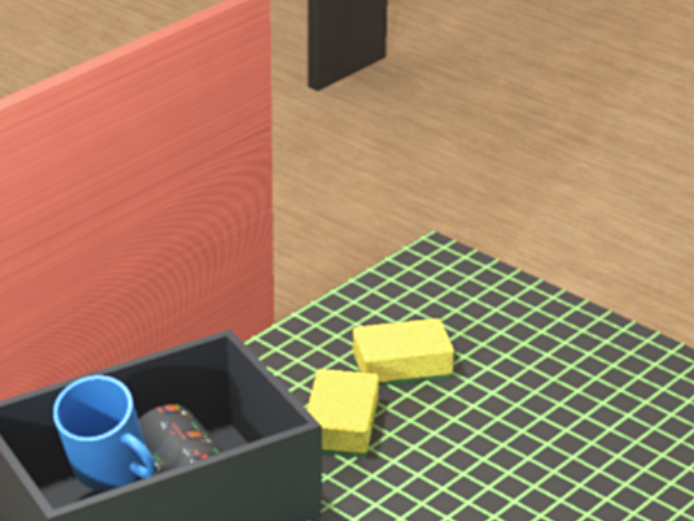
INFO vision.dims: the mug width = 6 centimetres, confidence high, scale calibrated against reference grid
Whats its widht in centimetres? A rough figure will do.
6 centimetres
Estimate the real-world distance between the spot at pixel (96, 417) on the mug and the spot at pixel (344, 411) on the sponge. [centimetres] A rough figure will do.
22 centimetres
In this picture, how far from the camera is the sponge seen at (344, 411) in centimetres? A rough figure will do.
167 centimetres
